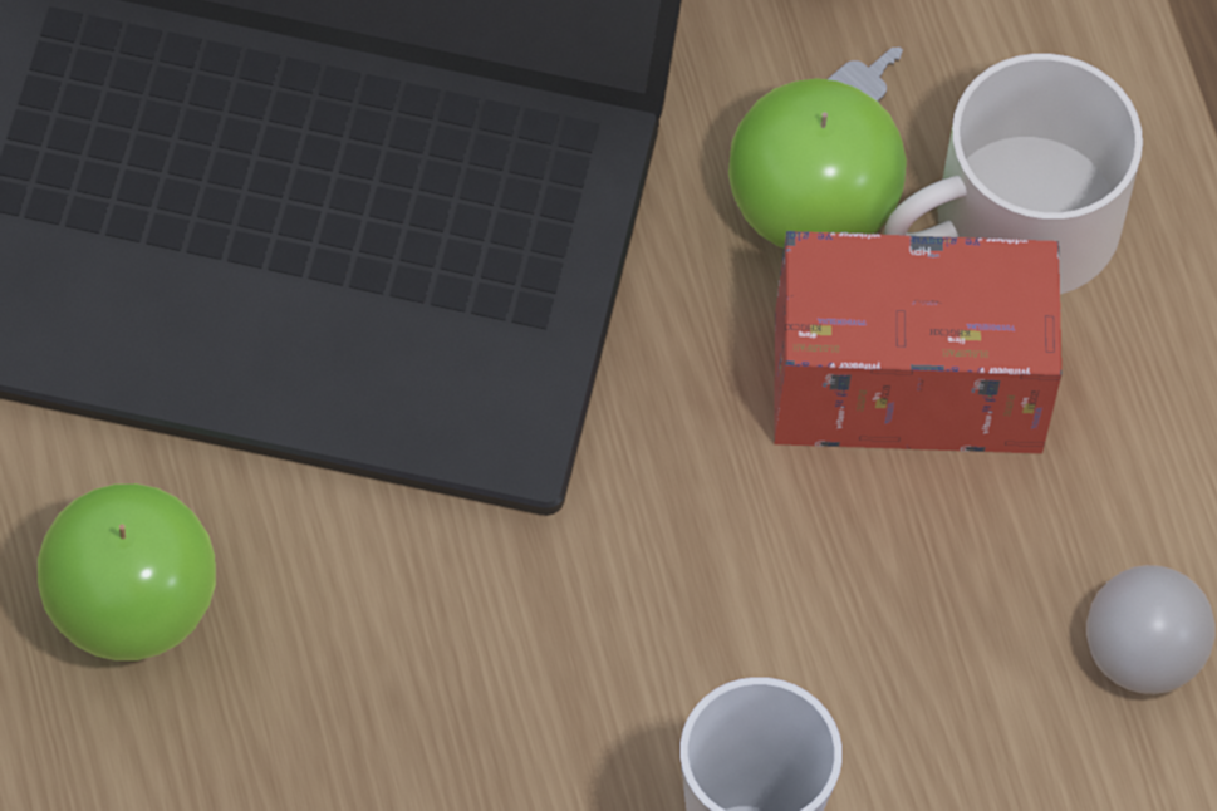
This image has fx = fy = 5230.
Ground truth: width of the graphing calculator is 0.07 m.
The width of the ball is 0.06 m.
